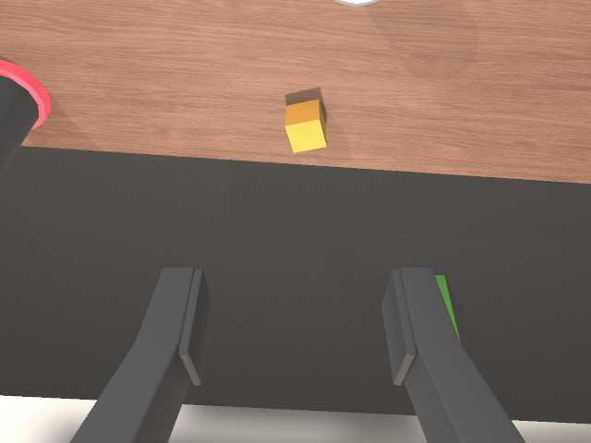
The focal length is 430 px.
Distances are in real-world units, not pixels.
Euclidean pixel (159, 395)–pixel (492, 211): 219.4 cm
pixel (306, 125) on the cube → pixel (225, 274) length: 210.2 cm
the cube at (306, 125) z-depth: 51.3 cm
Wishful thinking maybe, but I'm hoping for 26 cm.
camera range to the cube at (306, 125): 51.3 cm
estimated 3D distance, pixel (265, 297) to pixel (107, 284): 98.6 cm
